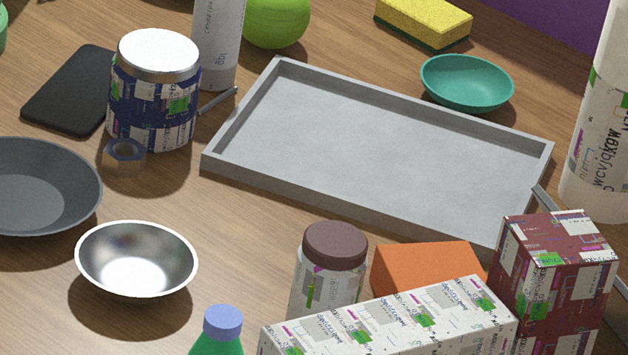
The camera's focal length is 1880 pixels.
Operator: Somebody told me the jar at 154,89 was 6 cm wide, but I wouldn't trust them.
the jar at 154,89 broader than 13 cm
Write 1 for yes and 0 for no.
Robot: 0
